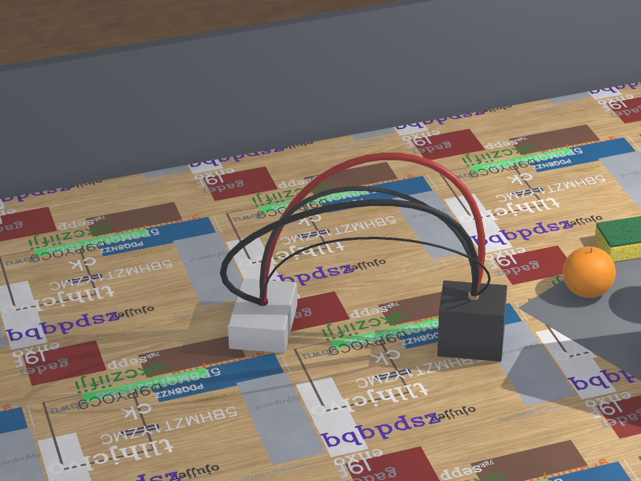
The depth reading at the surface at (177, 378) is 258 centimetres.
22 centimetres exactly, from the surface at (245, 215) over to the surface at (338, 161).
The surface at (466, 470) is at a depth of 234 centimetres.
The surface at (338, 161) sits 297 centimetres from the camera.
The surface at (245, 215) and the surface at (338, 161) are 22 centimetres apart.
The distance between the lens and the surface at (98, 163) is 291 centimetres.
